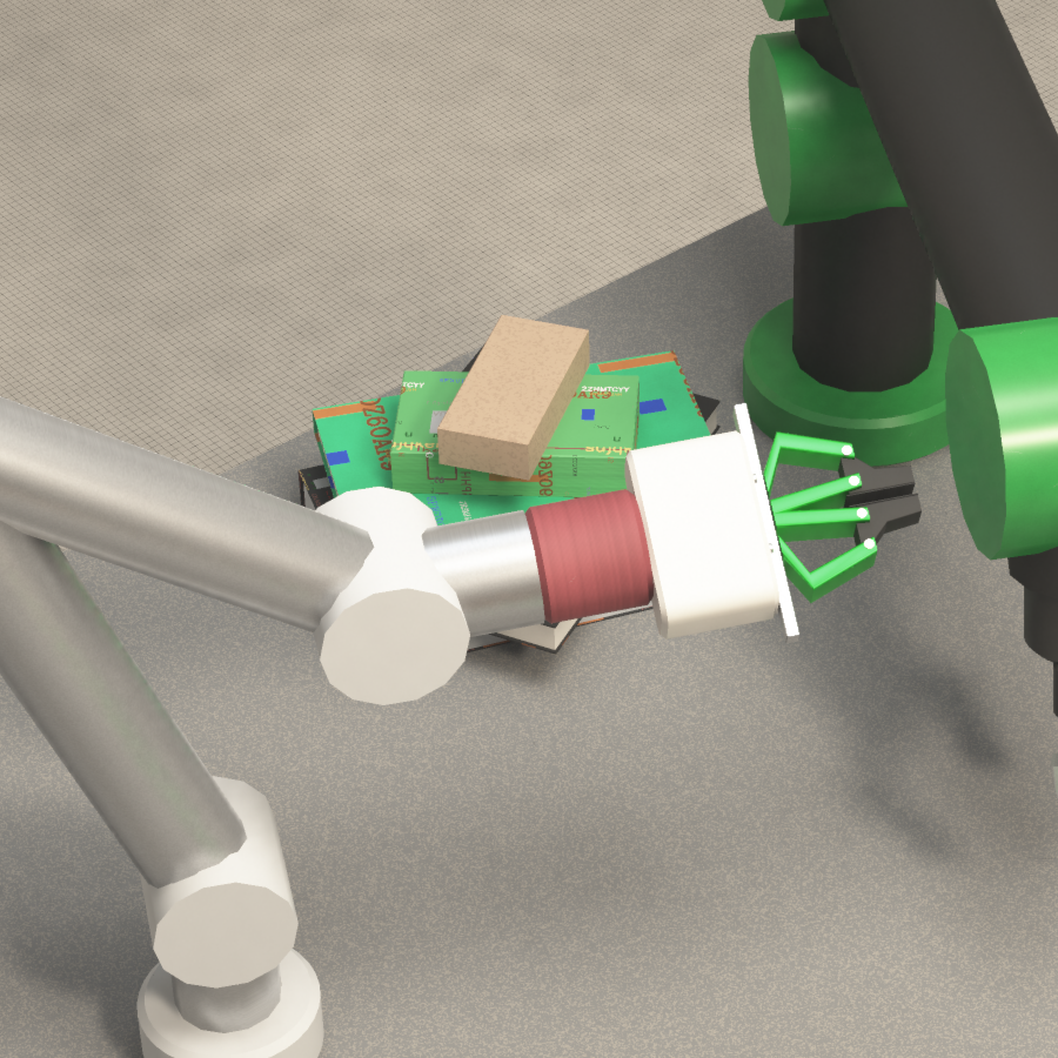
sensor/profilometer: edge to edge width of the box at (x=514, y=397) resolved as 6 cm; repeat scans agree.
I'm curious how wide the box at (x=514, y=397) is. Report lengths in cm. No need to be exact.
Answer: 6 cm
